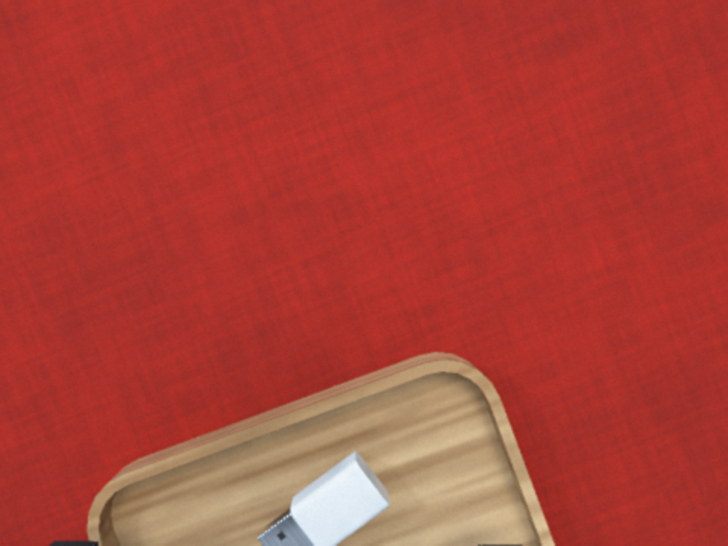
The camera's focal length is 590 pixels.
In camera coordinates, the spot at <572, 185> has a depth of 0.163 meters.
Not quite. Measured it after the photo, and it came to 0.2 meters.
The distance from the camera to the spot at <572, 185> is 0.2 meters.
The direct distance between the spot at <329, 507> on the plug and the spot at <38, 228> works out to 0.133 meters.
